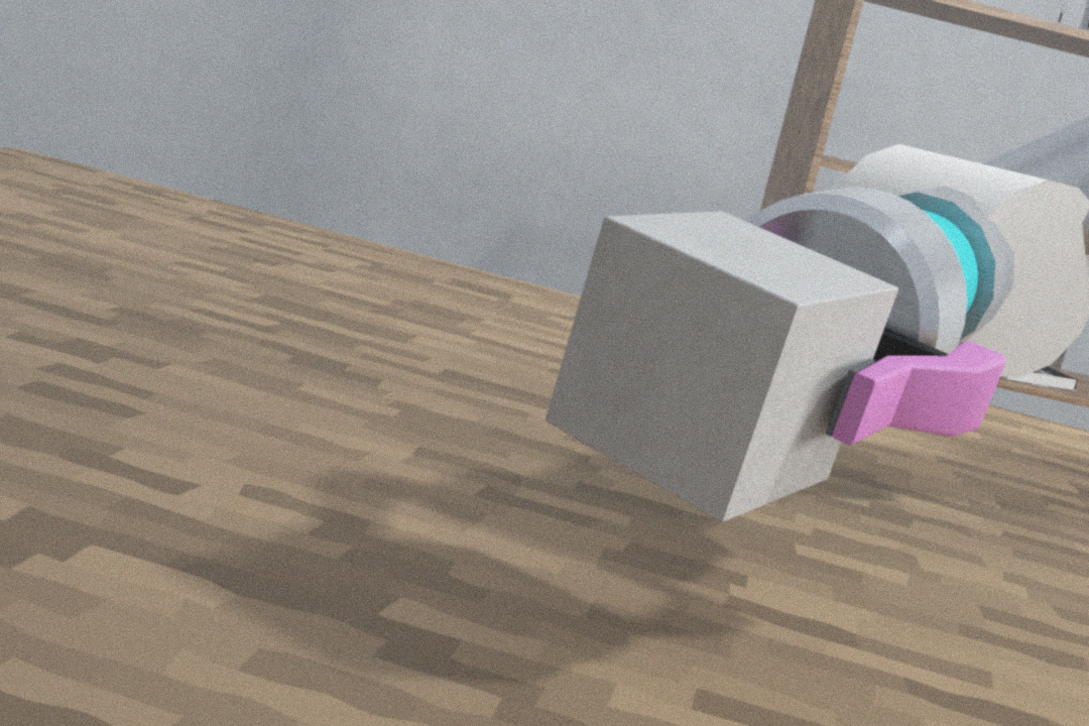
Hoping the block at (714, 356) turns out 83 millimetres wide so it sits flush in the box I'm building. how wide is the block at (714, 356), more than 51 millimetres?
Yes
